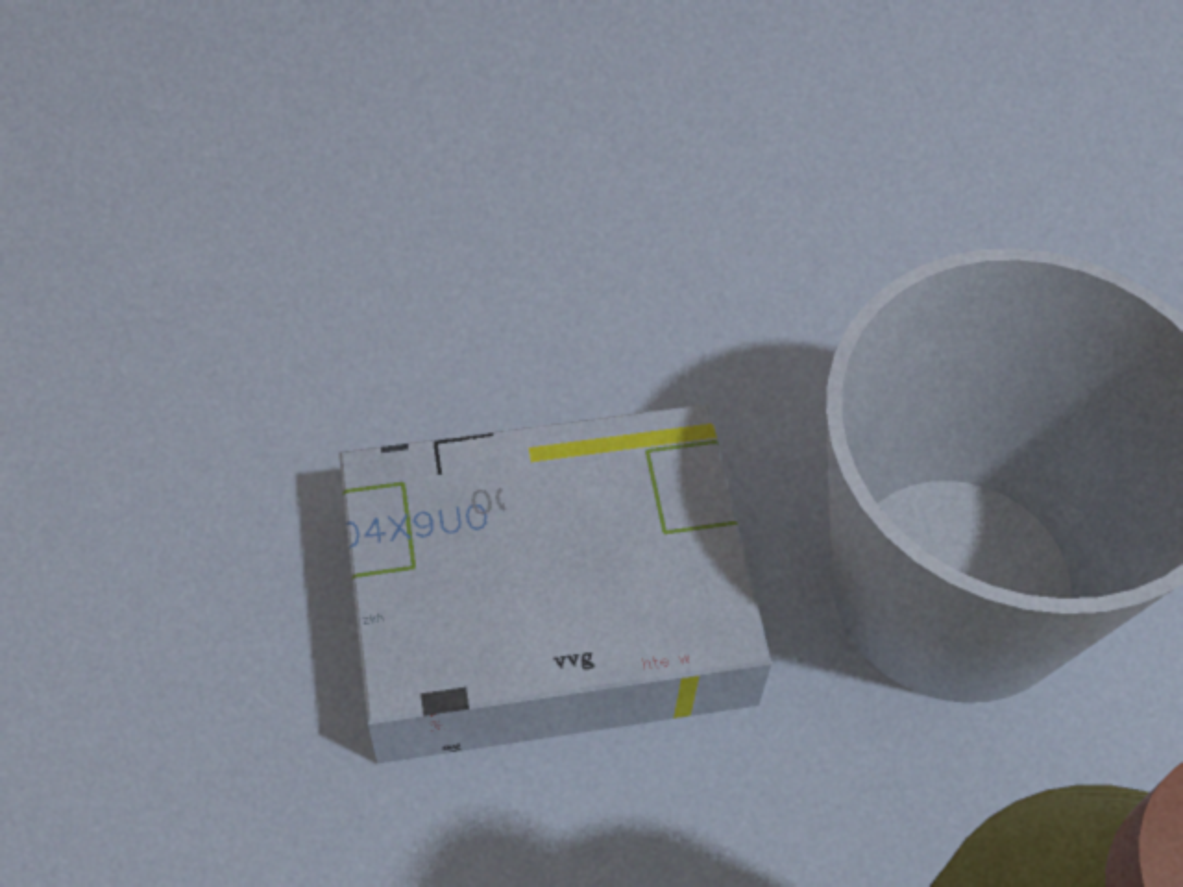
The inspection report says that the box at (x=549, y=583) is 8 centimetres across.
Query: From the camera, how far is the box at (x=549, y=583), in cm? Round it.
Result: 34
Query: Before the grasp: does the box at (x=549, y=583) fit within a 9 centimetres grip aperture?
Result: Yes.
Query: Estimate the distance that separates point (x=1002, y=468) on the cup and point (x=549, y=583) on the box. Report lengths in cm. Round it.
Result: 11
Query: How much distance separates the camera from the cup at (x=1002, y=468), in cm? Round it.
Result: 37
